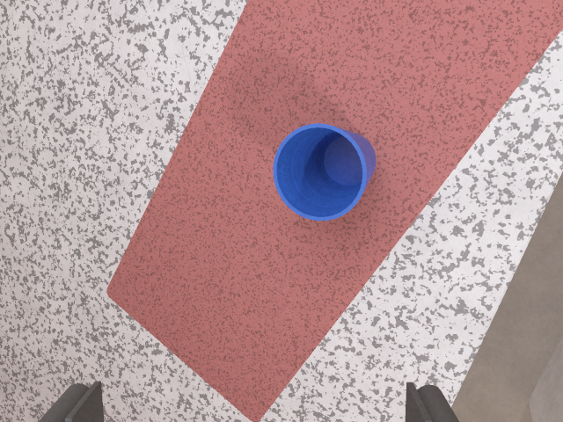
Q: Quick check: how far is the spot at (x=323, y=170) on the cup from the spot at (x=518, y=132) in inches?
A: 6.6 inches
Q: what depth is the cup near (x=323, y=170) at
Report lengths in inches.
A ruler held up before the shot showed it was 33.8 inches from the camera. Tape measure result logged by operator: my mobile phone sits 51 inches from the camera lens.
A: 33.8 inches
